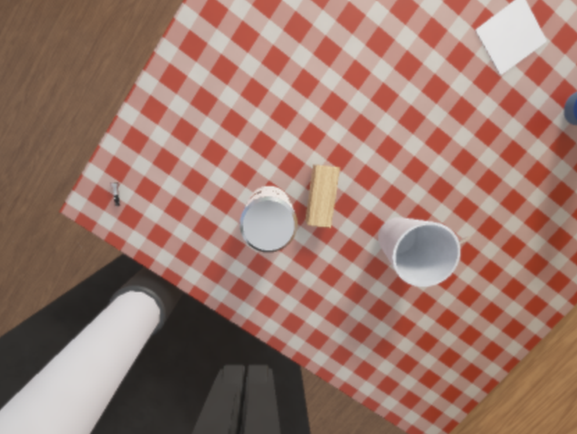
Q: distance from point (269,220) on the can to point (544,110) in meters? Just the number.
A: 0.43
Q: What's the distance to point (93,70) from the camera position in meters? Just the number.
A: 1.01
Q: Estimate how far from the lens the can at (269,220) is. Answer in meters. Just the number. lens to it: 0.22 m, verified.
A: 0.22
